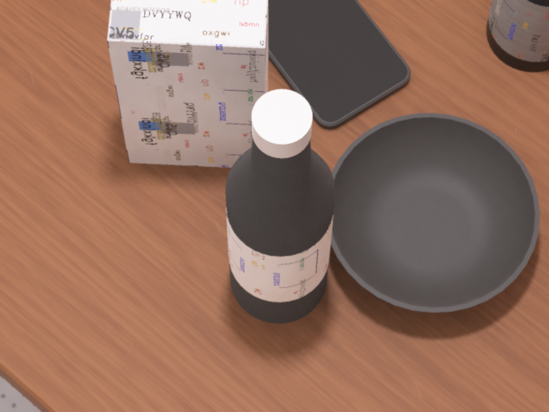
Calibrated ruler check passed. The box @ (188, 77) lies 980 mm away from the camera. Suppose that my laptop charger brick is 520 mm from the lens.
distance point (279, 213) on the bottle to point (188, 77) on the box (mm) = 115
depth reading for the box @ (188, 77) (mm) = 980
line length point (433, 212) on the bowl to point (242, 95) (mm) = 158
